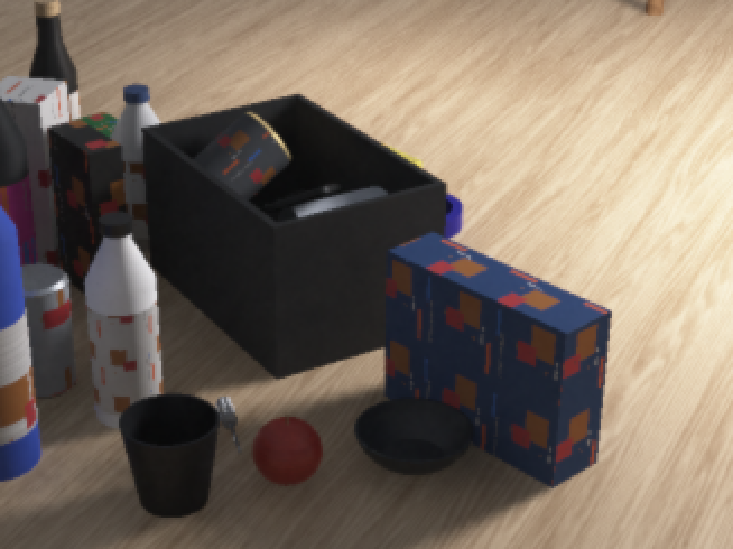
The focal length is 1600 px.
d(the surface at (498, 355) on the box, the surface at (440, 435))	0.11 m
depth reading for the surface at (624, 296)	1.78 m
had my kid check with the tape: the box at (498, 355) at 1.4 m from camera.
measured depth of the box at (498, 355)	1.4 m
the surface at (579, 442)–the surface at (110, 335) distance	0.43 m
